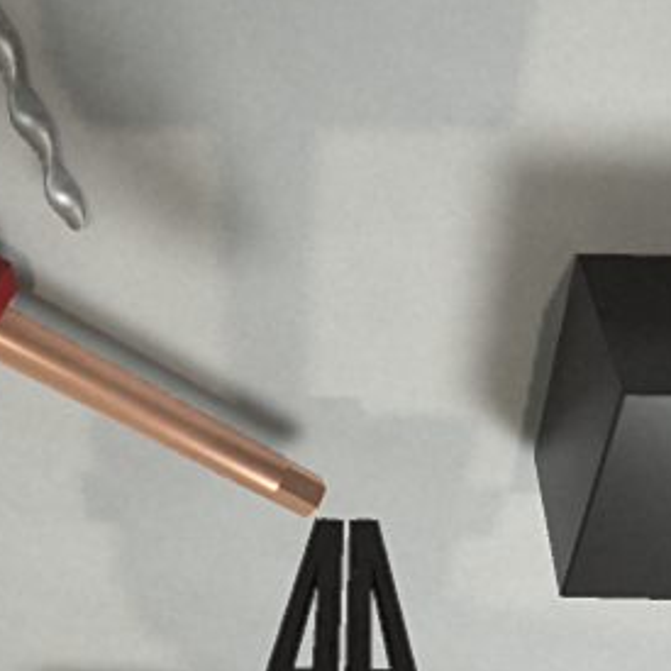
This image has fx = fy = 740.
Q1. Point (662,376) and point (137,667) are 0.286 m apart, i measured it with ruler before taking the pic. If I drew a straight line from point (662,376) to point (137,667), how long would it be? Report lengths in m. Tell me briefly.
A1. You said it's 0.286 m.

